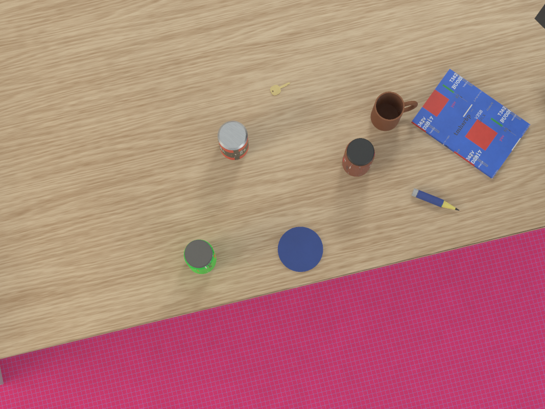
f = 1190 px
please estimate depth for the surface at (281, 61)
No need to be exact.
Around 9 ft.

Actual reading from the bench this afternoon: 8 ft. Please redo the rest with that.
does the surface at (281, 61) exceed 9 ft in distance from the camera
No.

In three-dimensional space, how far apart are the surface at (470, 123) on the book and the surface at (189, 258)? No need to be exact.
It comes to 2 ft.

